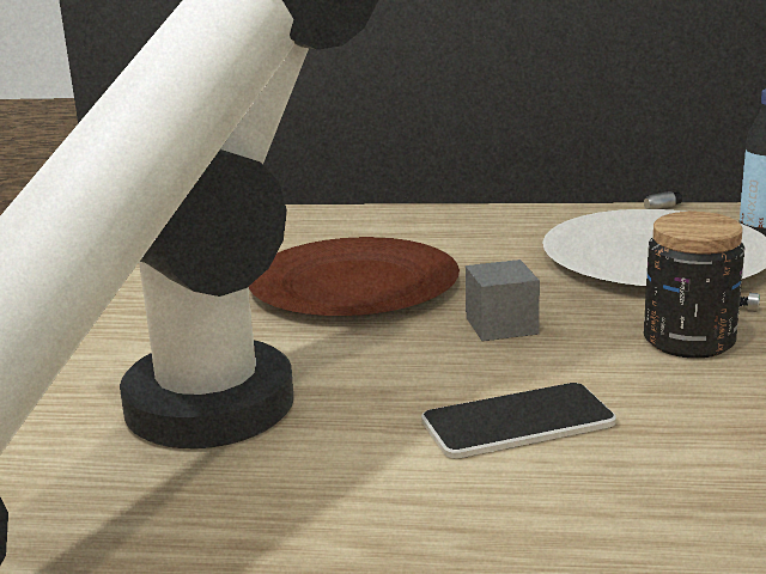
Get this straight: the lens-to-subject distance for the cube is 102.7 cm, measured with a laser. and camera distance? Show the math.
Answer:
Depth ≈ 102.7 cm (your figure)
Answer: 102.7 cm
